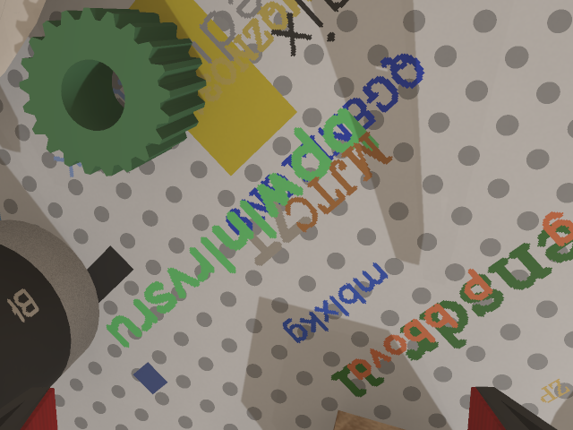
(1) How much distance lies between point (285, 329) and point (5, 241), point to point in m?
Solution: Estimated: 0.076 m.
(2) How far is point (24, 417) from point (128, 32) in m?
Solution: I get 0.075 m.
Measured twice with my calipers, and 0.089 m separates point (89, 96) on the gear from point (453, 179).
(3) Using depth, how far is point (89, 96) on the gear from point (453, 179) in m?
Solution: 0.089 m
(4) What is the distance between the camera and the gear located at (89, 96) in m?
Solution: That's 0.136 m.
